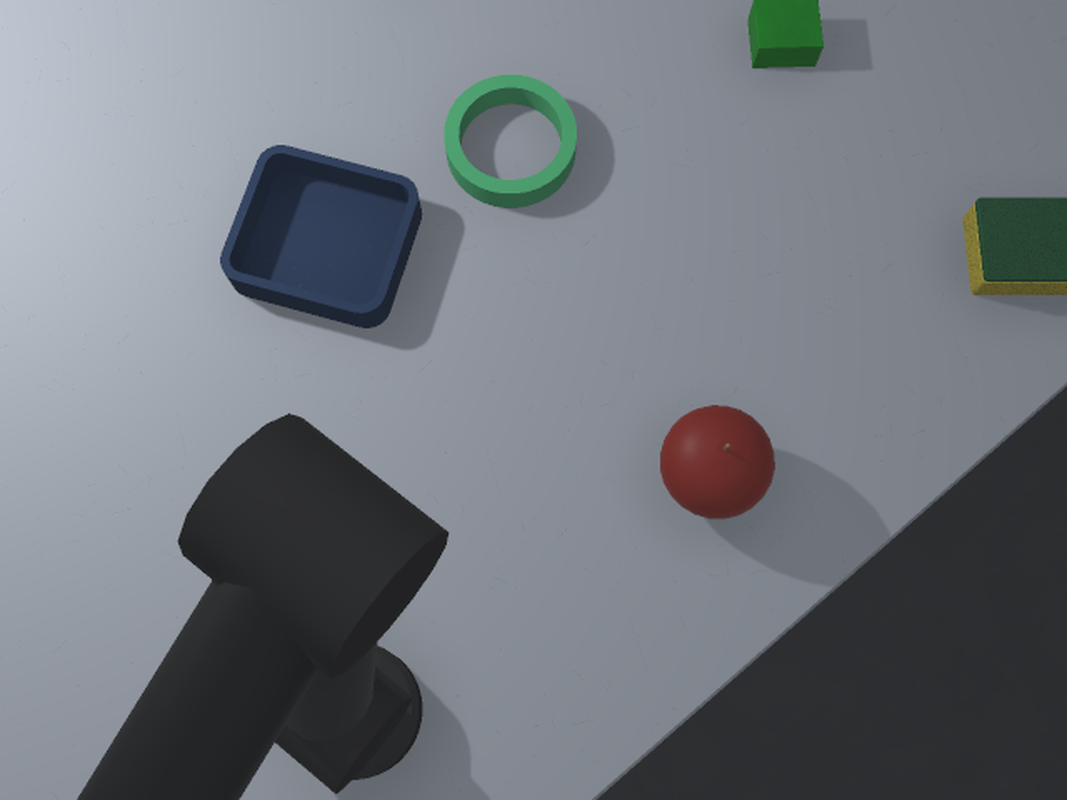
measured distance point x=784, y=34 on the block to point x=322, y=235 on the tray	37.7 cm
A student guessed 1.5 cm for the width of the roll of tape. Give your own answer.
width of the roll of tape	9.7 cm
